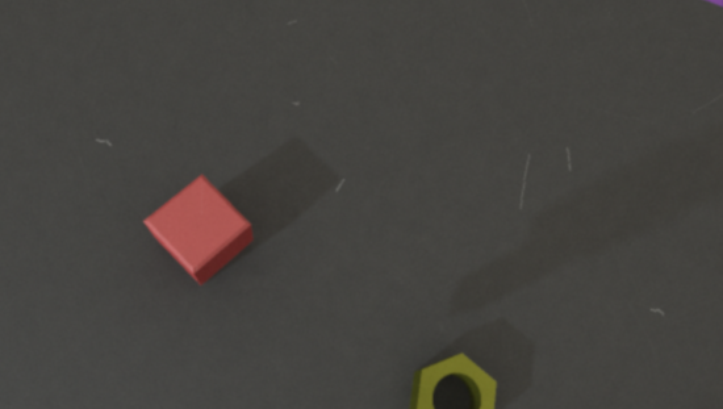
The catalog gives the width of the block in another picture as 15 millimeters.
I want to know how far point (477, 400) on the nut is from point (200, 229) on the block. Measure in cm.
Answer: 10.7 centimetres.
